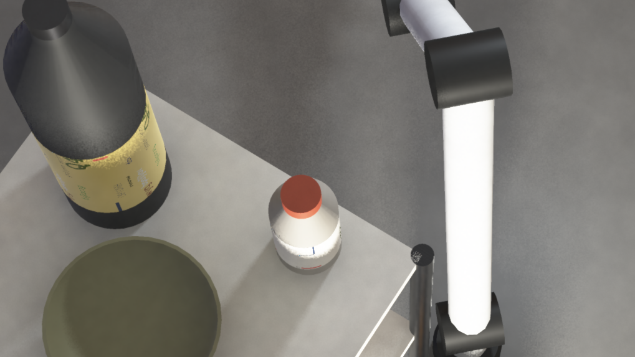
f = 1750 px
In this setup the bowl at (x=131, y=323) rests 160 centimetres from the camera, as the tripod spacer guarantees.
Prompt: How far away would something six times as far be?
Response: 960 centimetres

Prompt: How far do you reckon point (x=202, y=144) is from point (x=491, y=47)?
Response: ~30.2 centimetres

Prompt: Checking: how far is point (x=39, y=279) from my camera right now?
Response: ~162.4 centimetres

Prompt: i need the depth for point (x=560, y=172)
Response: ~244.1 centimetres

